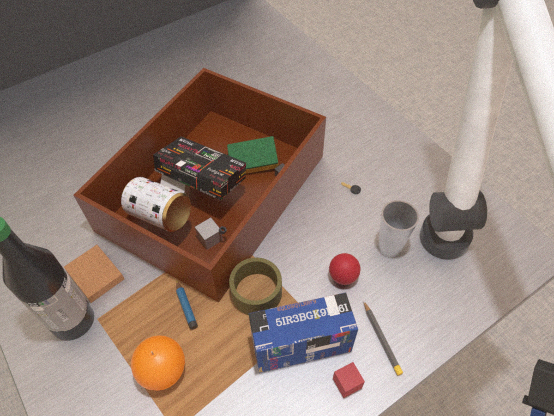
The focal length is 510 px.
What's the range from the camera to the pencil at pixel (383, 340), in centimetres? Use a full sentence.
The z-distance from the camera to the pencil at pixel (383, 340) is 86.1 centimeters.

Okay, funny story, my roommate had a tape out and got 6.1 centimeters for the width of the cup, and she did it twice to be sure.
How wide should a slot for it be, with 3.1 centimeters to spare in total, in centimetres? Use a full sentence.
That comes to 9.2 centimeters.

